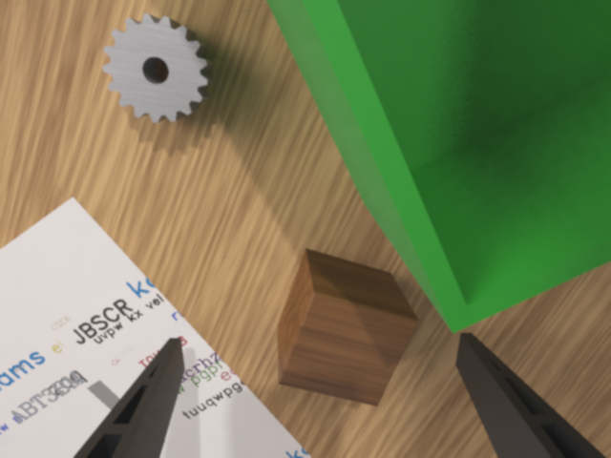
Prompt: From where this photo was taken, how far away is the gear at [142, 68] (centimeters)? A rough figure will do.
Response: 13 cm

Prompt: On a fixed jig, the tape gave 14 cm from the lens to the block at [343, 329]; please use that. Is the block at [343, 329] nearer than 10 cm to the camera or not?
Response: No

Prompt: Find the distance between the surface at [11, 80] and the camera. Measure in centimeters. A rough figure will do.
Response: 14 cm

